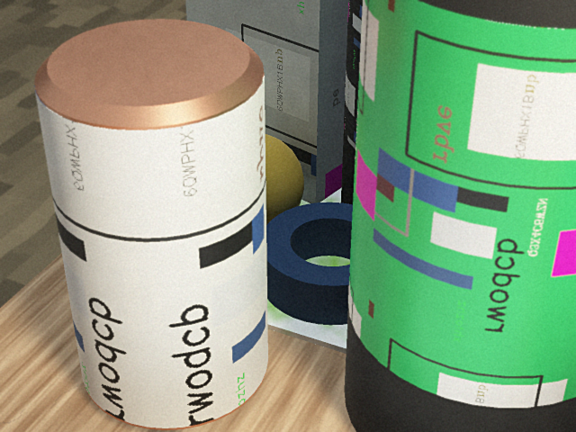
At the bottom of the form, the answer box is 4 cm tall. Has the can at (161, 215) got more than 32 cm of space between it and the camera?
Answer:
Nope.
